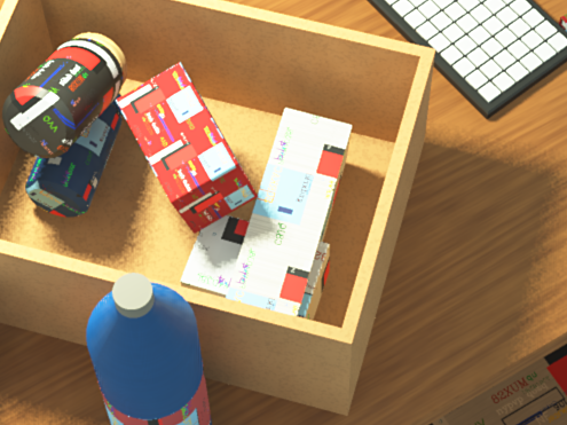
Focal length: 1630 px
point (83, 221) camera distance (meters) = 1.6
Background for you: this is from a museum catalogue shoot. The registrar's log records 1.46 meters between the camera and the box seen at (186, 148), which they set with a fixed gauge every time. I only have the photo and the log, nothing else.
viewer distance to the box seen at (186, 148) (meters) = 1.46
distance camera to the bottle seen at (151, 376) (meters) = 1.27
